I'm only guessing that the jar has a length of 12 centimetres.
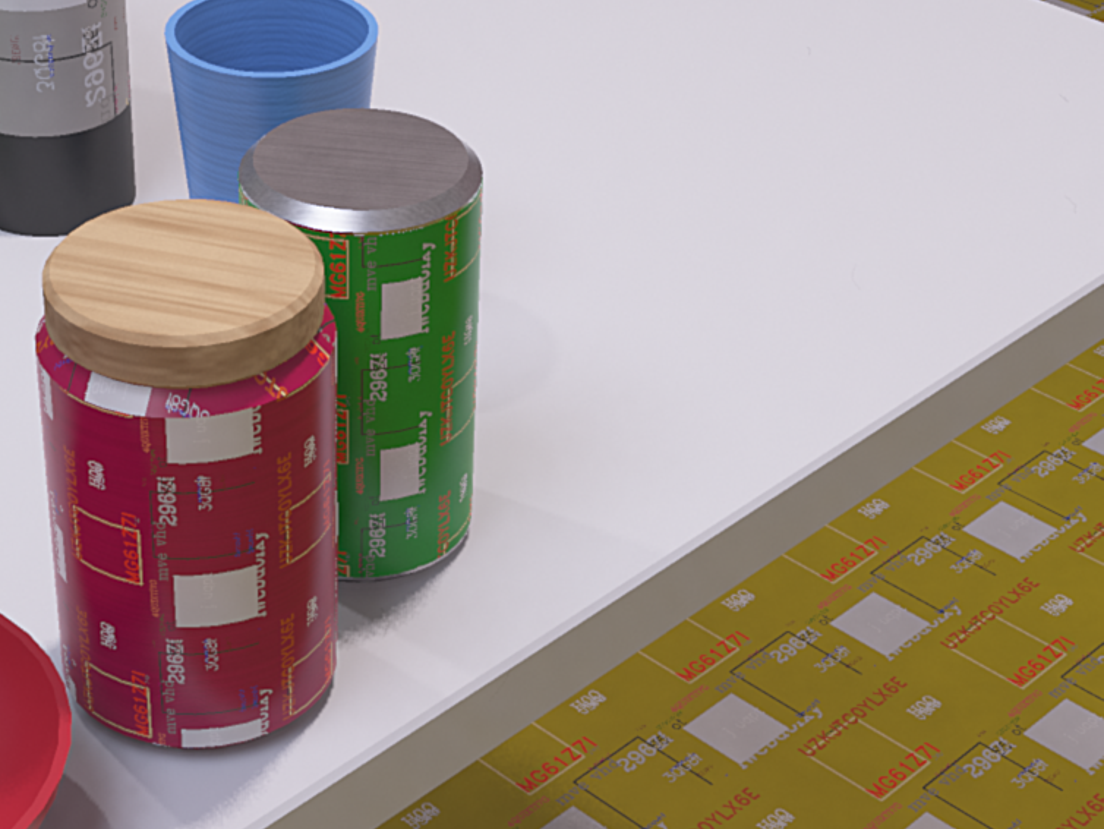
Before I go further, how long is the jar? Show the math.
Distance ≈ 63.1 cm
Opposite edges: (185, 199), (188, 747)
Span in the image = √((188 - 185)² + (747 - 199)²) = 548 px
Focal length ≈ 2460 px
Real span = distance · span in the image / focal length = 63.1 · 548 / 2460 = 14.1 cm
